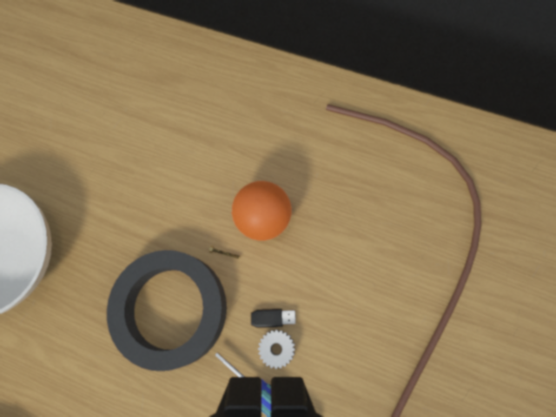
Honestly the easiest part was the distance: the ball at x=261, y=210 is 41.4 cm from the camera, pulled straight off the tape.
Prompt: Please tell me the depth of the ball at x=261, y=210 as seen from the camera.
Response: 41.4 cm

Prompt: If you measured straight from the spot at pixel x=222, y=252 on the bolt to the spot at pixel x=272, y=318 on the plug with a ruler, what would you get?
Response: 8.1 cm

